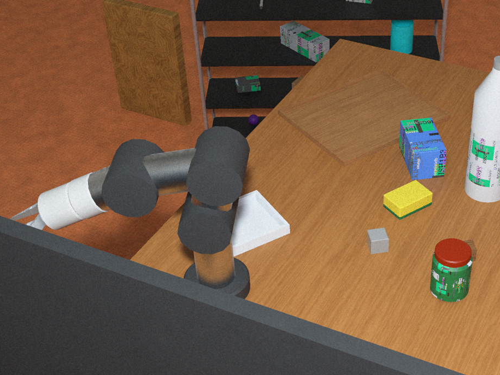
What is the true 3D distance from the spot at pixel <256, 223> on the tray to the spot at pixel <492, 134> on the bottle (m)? I get 0.5 meters.
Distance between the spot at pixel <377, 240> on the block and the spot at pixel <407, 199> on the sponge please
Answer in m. 0.14 meters or so.
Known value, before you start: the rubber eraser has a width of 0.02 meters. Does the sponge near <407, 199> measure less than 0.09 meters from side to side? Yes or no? yes
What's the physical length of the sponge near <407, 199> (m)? Looks like 0.09 meters.
